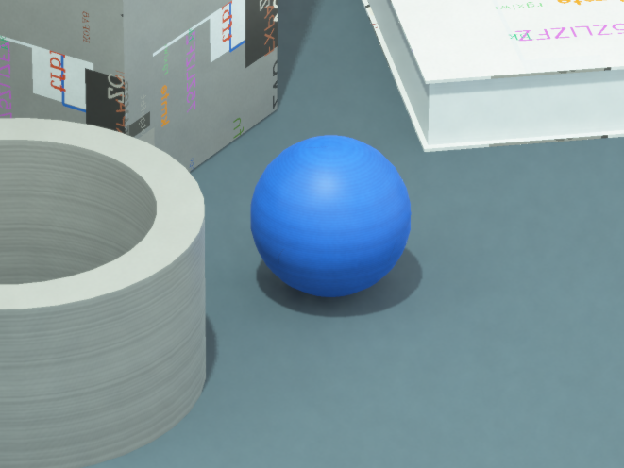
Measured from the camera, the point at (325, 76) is 127 centimetres away.
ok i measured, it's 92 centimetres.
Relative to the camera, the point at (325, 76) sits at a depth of 92 centimetres.
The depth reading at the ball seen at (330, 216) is 82 centimetres.
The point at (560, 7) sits 91 centimetres from the camera.
